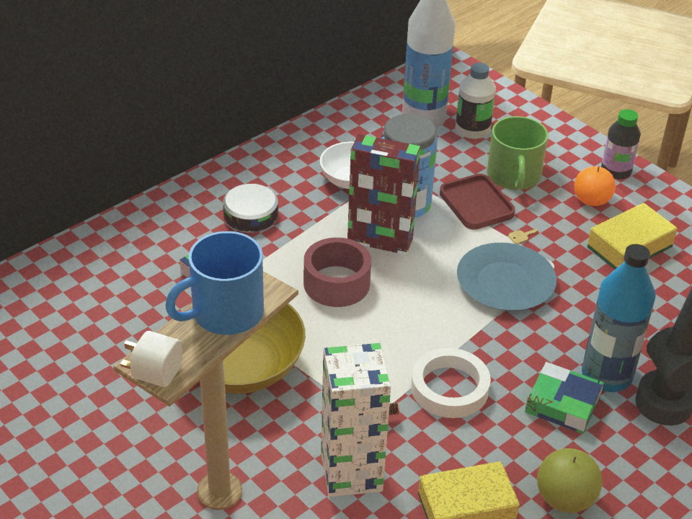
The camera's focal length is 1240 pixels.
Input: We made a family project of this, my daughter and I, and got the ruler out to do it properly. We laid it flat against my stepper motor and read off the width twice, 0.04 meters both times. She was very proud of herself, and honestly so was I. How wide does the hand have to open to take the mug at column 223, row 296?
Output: 0.09 meters
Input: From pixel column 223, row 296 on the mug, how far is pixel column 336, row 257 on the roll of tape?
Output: 0.56 meters
